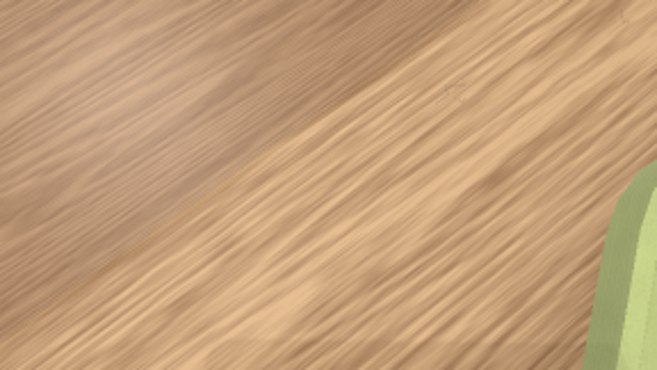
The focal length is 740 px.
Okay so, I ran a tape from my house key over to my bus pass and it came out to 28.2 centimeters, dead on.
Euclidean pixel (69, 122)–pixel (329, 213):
66.2 centimeters
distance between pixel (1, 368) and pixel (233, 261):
5.7 centimeters
